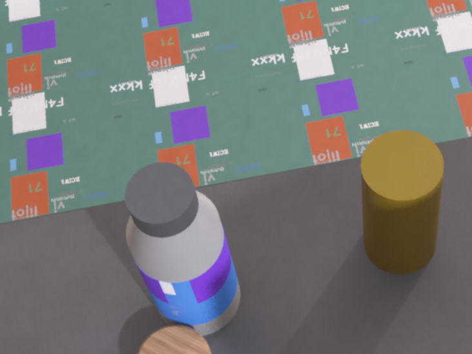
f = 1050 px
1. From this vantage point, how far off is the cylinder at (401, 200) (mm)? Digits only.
464
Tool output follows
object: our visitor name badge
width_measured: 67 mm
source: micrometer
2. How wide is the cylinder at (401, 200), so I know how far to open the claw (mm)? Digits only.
36
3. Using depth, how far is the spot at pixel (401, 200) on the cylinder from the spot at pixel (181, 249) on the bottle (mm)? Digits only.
100
